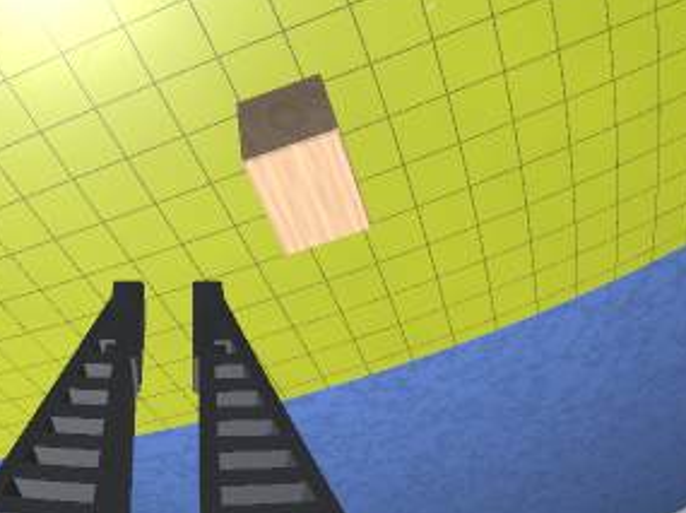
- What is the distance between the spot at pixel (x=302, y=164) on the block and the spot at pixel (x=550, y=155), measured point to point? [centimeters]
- 12.1 cm
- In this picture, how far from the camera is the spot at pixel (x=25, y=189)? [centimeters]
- 21.8 cm
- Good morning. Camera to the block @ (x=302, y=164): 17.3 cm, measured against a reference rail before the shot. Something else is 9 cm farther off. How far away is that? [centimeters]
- 26.3 cm
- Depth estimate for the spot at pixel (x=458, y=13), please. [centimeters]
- 18.6 cm
